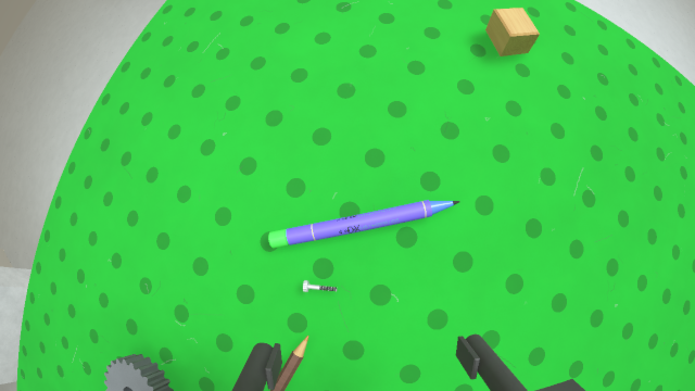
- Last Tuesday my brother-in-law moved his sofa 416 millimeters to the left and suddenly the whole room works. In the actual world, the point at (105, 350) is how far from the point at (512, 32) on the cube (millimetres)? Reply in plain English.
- Straight-line distance, the point at (512, 32) on the cube to the point at (105, 350): 411 millimeters.
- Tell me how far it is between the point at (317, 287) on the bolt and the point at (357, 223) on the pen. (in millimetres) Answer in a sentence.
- The 3D distance between the point at (317, 287) on the bolt and the point at (357, 223) on the pen comes to 46 millimeters.
